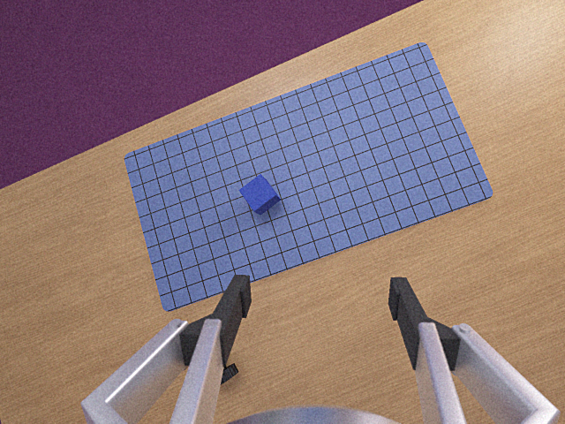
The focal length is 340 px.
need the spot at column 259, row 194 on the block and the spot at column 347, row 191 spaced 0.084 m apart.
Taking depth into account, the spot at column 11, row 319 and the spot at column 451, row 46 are 0.659 m apart.
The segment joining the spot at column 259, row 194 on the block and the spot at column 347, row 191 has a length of 0.105 m.
